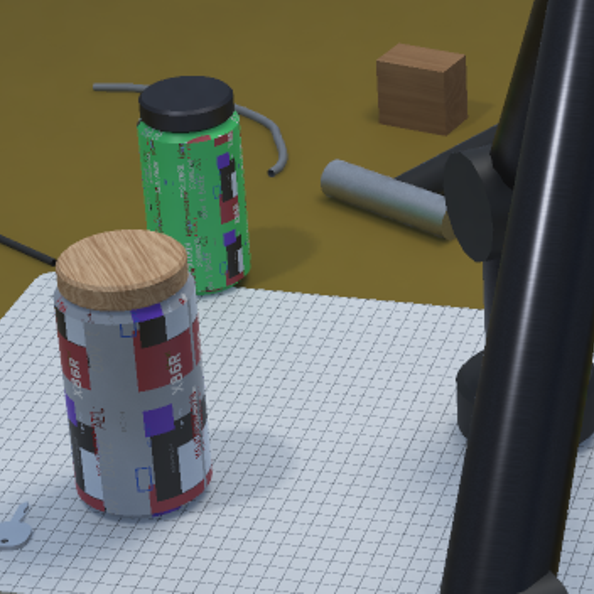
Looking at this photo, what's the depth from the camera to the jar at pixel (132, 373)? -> ~1.33 m.
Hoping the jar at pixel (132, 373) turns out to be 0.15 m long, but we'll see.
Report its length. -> ~0.16 m.
